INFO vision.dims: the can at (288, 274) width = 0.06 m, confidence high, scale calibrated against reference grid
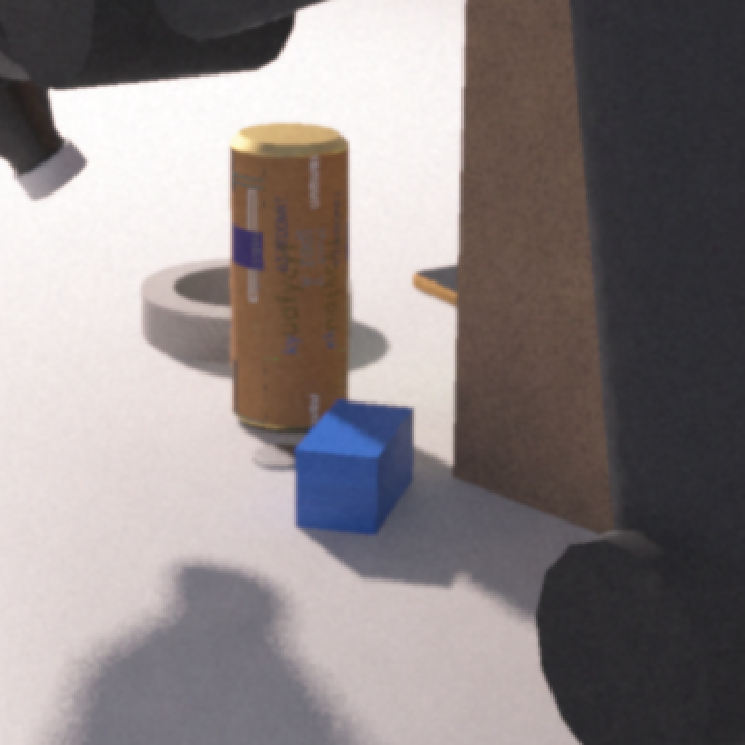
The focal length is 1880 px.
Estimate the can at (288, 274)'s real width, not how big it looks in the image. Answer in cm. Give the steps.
True size = 6.0 cm (your figure)
So the width is 6.0 cm.
